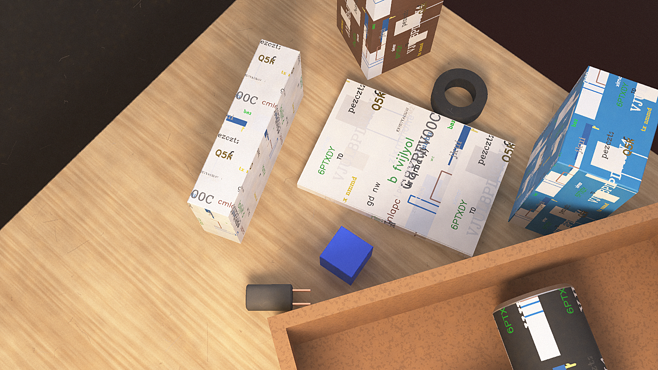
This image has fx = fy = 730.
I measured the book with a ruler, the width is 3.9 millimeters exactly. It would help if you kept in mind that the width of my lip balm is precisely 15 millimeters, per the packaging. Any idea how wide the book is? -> I think there's been a mix-up: it looks like 126 millimeters, not 3.9 millimeters.
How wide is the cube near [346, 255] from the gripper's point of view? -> 38 millimeters.
